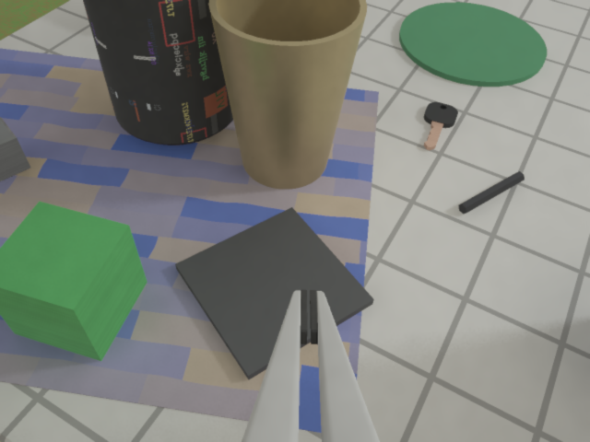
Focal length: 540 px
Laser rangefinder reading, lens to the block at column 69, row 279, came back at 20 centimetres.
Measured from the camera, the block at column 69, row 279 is 20 centimetres away.
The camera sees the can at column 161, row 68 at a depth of 26 centimetres.
